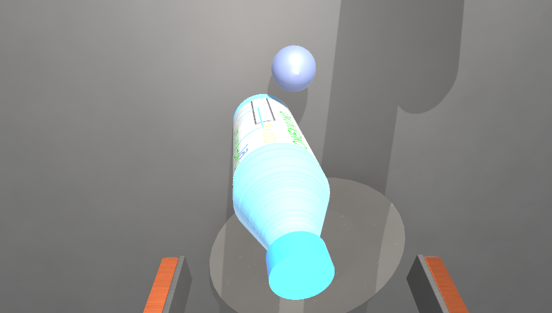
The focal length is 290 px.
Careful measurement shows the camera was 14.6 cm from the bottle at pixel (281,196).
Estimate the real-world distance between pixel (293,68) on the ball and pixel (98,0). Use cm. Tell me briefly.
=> 16.1 centimetres
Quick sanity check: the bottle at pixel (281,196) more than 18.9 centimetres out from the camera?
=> no
